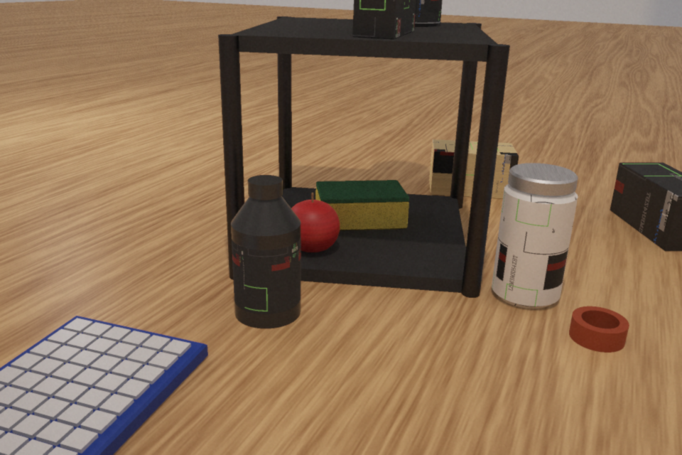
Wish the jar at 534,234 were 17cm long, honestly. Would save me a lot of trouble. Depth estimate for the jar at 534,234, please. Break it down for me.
True size ≈ 13.8 cm
Opposite edges: (522, 306), (545, 163)
Apparent size = √((545 − 522)² + (306 − 163)²) = 145 px
Focal length ≈ 630 px
Depth = focal length × true size ÷ apparent size = 630 × 13.8 ÷ 145 = 60.0 cm
